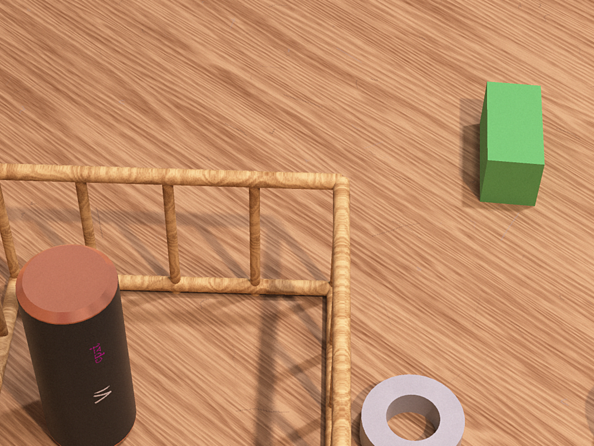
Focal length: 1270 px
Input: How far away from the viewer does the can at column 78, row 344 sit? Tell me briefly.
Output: Its depth is about 666 mm.
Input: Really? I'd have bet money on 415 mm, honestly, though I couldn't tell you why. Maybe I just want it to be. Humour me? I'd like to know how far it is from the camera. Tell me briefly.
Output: Looks like 666 mm.
